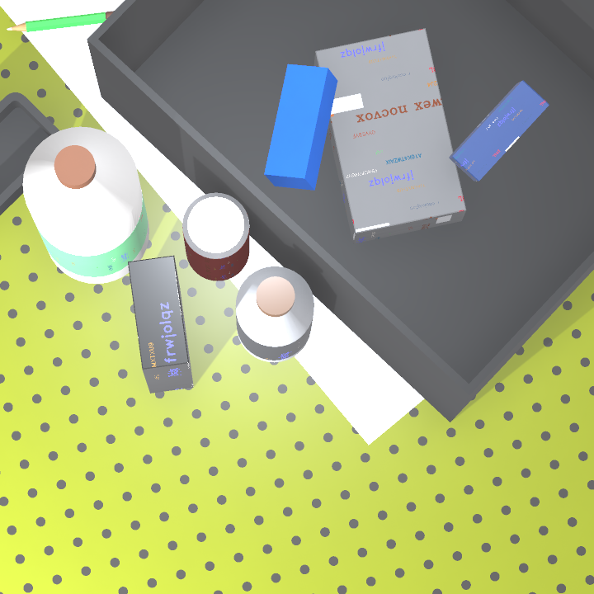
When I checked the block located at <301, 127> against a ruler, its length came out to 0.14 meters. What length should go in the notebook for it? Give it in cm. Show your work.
Real size = 14.0 cm, as given
Answer: 14.0 cm
